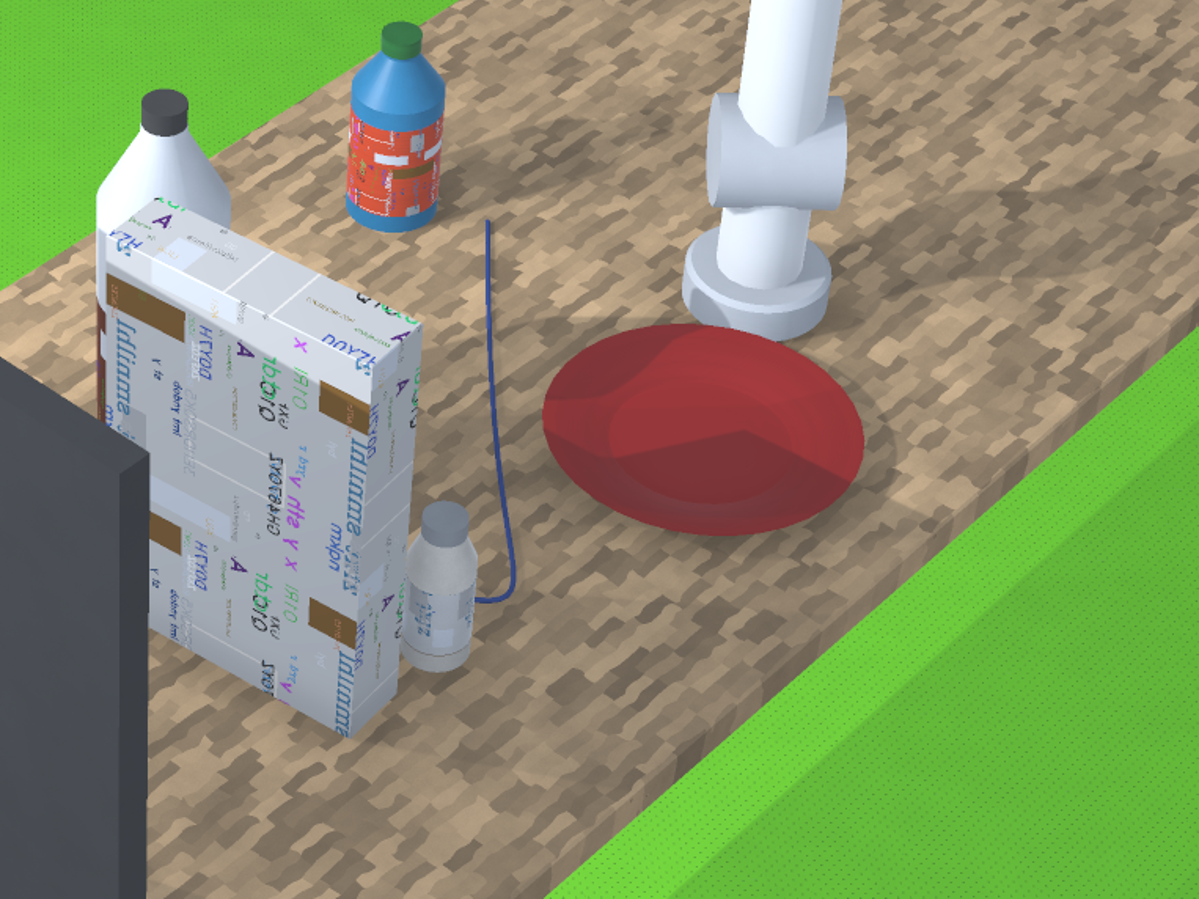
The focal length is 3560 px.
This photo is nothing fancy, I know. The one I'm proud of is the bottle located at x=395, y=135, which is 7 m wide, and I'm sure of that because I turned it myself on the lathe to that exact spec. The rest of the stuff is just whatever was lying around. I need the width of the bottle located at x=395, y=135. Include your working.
7 m can't be right, so I'll go by the picture.
Distance from the camera ≈ 262.7 cm
Opposite edges: (349, 124), (441, 130)
Apparent size = √((441 − 349)² + (130 − 124)²) = 92 px
True size = distance from the camera × apparent size / focal length = 262.7 × 92 / 3560 = 6.8 cm
